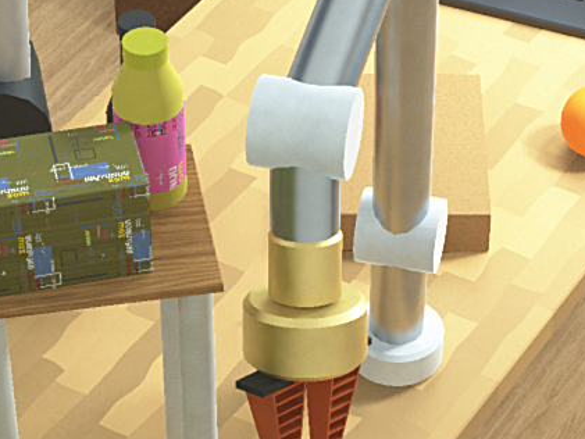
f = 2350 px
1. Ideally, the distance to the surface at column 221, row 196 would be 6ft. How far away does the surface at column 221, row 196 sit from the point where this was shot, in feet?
~7ft
